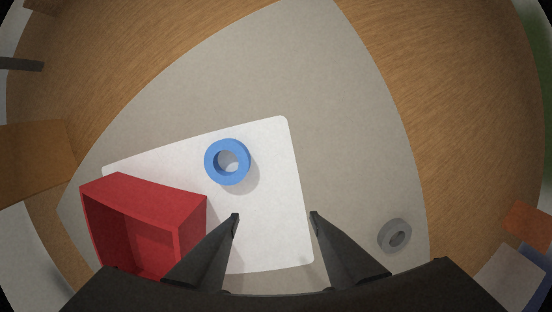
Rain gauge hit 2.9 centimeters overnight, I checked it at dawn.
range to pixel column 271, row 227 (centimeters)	25.6
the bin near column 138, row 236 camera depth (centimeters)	26.4
